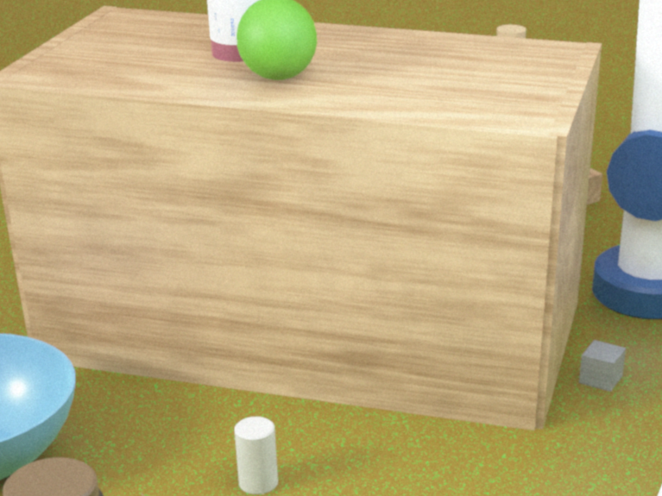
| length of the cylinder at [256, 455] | 6.2 cm. |
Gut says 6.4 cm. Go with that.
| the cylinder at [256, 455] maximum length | 6.2 cm. |
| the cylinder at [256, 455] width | 3.1 cm. |
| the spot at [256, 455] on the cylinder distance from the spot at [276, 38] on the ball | 33.6 cm. |
